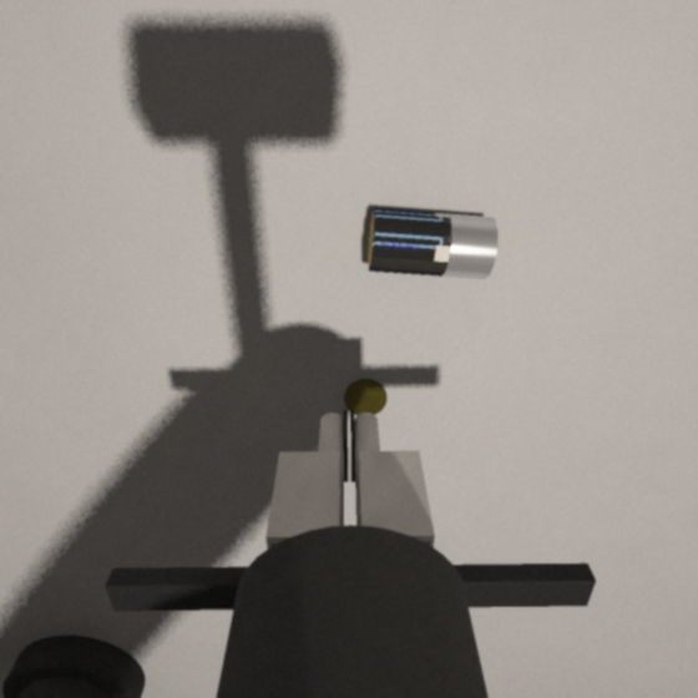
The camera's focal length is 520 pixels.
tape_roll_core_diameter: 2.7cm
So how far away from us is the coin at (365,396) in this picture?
about 26.5cm
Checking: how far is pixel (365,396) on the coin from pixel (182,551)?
about 15.8cm
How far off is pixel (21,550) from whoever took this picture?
about 31.5cm
